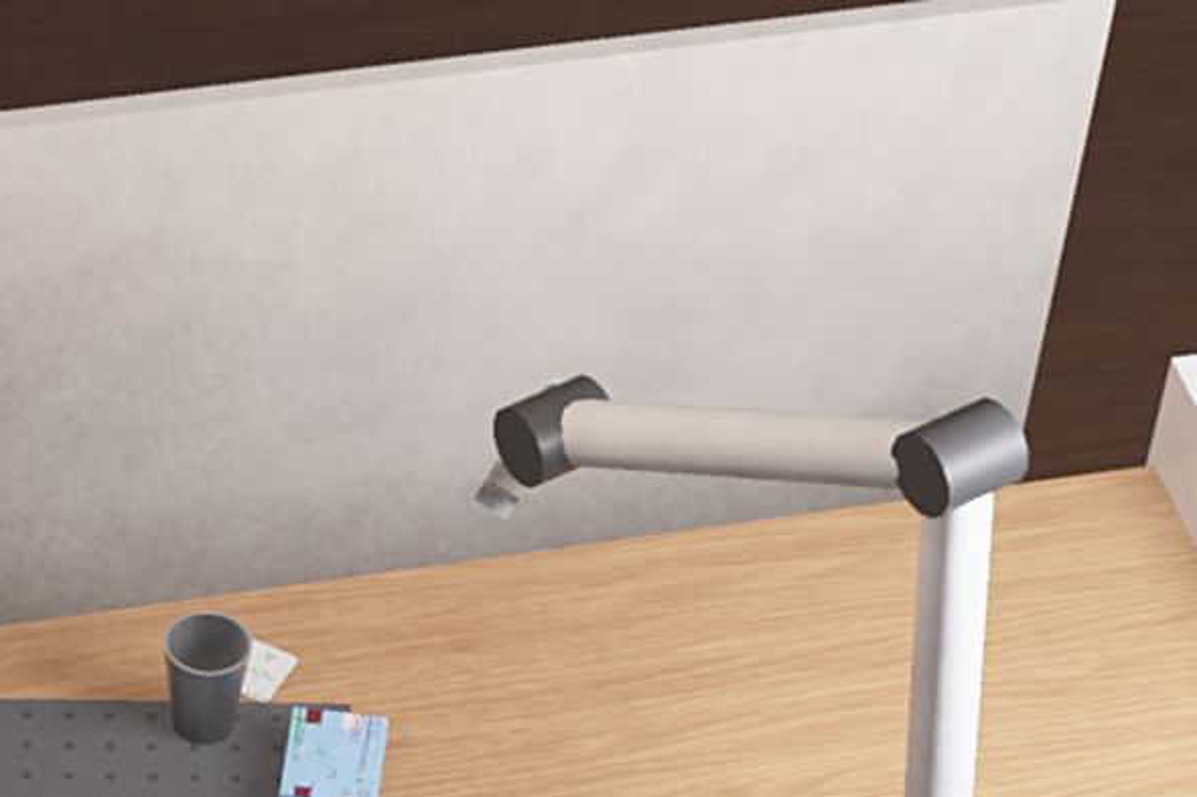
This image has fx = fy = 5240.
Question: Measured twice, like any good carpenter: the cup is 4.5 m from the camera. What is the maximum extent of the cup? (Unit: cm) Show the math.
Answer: Depth ≈ 450.0 cm (given)
Edges: (207, 611), (207, 743)
Size in pixels = 743 - 611 = 132 px
Real size = depth · size in pixels / focal length = 450.0 · 132 / 5240 = 11.3 cm
